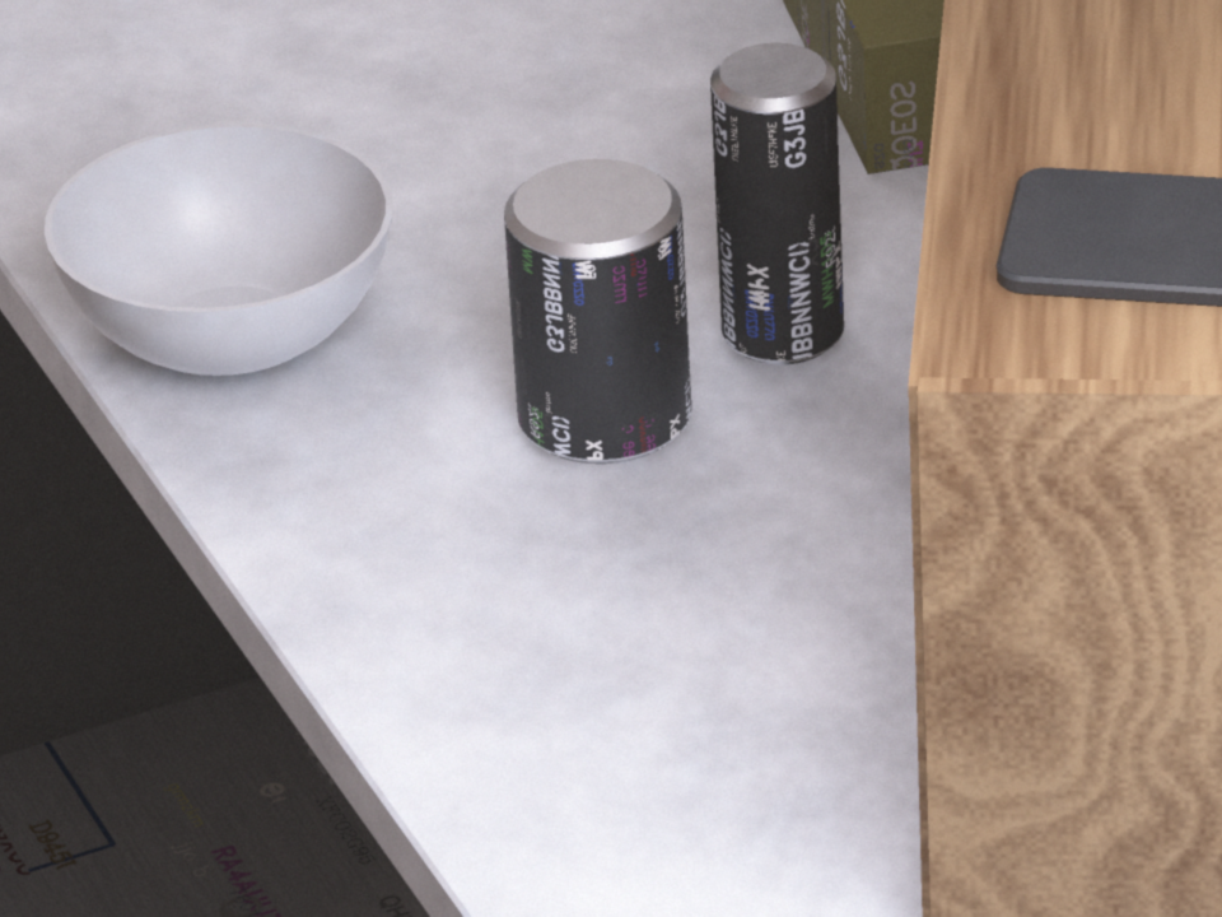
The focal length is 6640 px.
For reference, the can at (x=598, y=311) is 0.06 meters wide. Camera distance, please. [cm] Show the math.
True span = 6.0 cm (as stated)
Endpoints: (511, 315), (687, 307)
Span in the image = √((687 - 511)² + (315 - 307)²) = 176 px
Depth = focal length × true span / span in the image = 6640 × 6.0 / 176 = 226.4 cm
